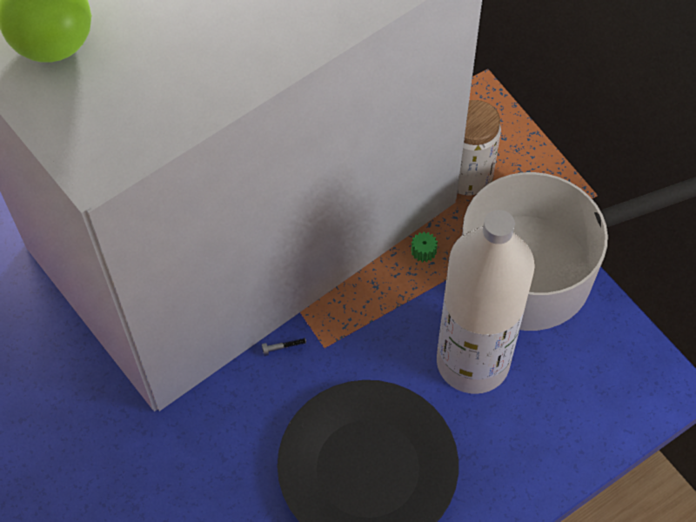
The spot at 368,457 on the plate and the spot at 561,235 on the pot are 0.39m apart.
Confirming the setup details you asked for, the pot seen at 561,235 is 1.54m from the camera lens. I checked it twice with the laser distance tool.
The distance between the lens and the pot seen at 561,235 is 1.54m.
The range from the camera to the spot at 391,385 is 1.42m.
